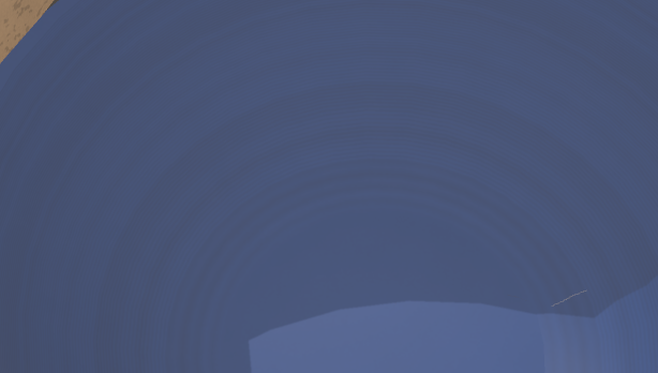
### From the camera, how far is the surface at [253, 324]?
291 mm.

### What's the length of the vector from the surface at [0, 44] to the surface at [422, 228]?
106 mm.

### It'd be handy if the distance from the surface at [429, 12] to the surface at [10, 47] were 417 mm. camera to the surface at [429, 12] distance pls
298 mm.

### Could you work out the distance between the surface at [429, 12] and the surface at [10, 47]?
99 mm.

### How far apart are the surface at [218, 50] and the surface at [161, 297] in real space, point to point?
53 mm.

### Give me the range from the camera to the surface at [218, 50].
294 mm.

